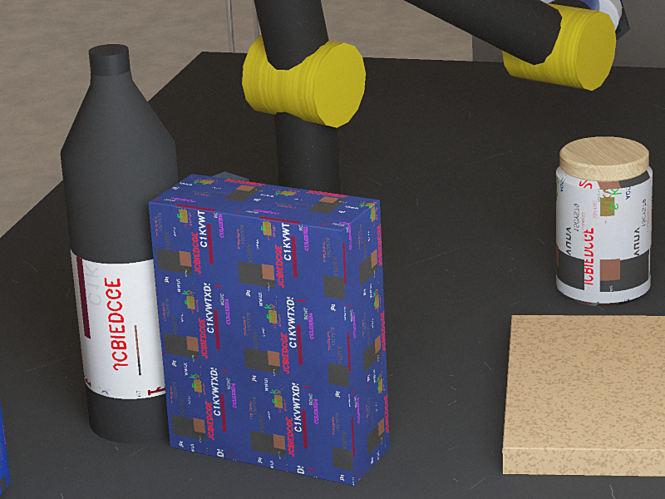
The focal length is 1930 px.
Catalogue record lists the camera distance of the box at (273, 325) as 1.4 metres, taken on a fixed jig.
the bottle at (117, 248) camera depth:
1.4 metres
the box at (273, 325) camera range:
1.4 metres
